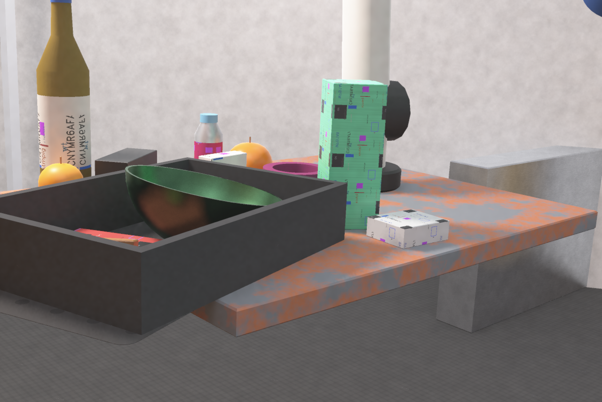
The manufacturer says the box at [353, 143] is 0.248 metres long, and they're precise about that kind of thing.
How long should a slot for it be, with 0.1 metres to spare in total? 0.348 metres
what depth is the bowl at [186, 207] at 1 metre
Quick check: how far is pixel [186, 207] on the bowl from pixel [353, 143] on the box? 0.35 metres
